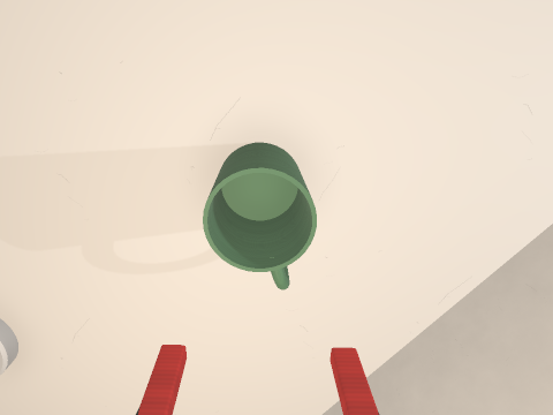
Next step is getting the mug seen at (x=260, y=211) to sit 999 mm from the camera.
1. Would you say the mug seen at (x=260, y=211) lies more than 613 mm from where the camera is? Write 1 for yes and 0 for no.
0
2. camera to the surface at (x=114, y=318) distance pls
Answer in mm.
The camera sees the surface at (x=114, y=318) at a depth of 334 mm.
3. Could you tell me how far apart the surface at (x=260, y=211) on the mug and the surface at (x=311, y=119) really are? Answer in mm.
Measured in 3D, the distance from the surface at (x=260, y=211) on the mug to the surface at (x=311, y=119) is 90 mm.
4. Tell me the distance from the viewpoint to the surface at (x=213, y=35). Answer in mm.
The camera sees the surface at (x=213, y=35) at a depth of 242 mm.
